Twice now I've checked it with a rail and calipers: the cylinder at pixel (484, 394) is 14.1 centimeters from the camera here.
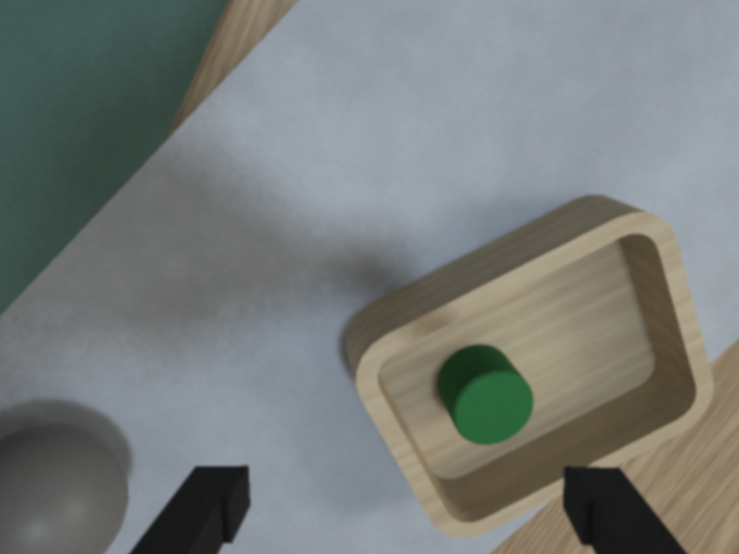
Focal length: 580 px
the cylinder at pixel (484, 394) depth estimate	14.1 centimeters.
